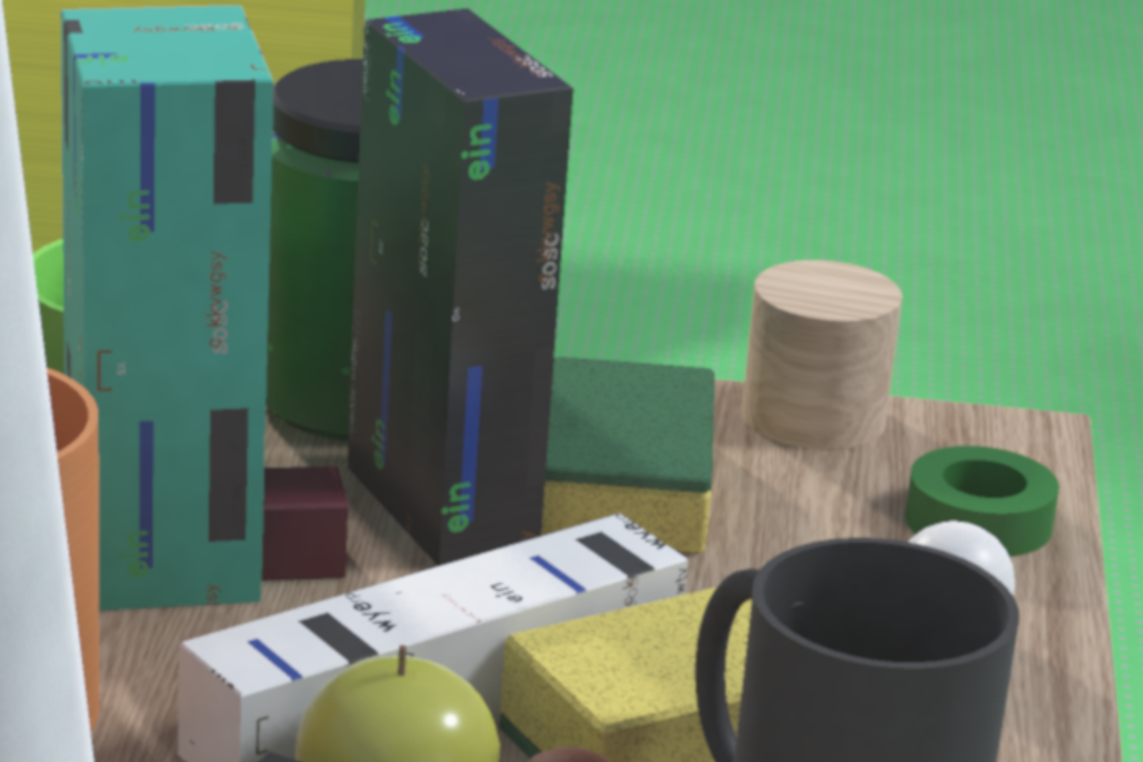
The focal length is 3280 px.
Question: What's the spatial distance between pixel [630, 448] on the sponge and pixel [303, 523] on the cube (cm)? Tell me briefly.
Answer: Around 13.3 cm.

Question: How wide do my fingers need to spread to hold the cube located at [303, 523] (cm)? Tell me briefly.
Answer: 3.1 cm or so.

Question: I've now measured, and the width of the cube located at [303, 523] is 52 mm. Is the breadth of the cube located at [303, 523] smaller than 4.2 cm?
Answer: No.

